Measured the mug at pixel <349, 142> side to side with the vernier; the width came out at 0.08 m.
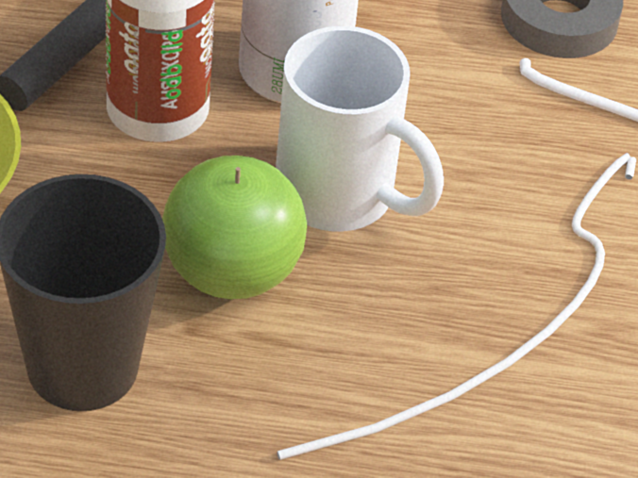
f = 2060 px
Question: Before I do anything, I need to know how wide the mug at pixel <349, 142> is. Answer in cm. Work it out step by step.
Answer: Actual span ≈ 8.0 cm (as stated)
So the width is 8.0 cm.
